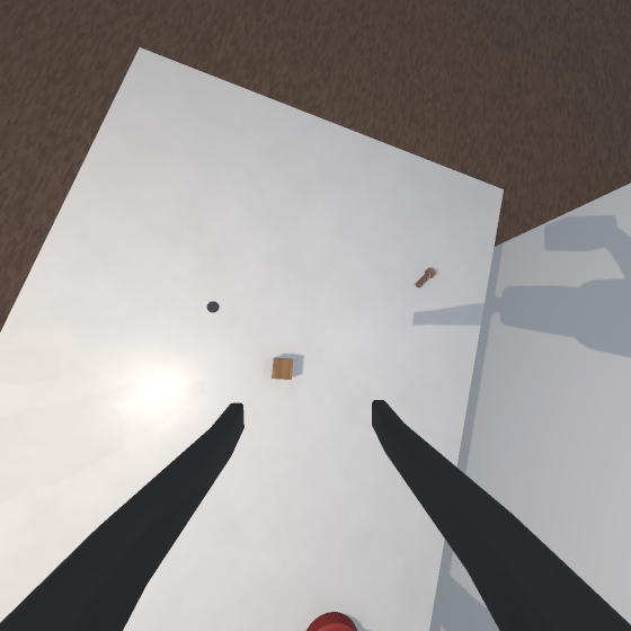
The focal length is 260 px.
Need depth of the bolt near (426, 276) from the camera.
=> 481 millimetres.
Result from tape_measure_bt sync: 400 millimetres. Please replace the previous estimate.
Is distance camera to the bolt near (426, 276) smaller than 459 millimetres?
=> Yep.
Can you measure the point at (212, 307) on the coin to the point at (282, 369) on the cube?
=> 128 millimetres.
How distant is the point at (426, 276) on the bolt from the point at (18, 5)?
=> 1919 millimetres.
